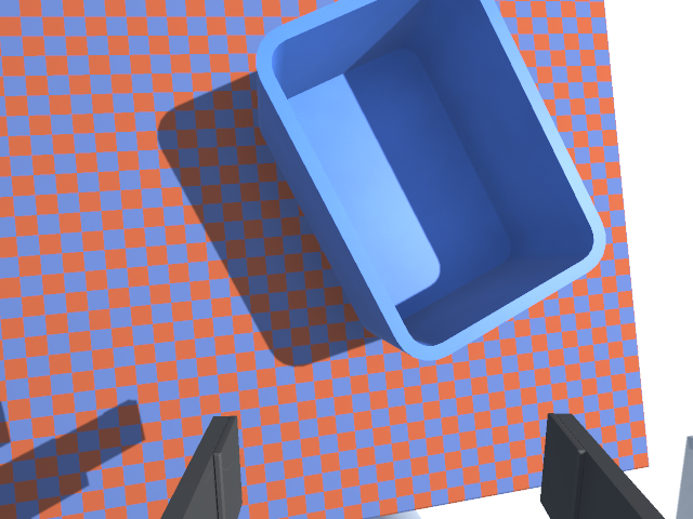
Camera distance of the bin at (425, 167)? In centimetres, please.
30.4
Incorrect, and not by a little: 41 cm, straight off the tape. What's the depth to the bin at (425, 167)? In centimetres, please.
41
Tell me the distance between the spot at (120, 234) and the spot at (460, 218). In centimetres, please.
28
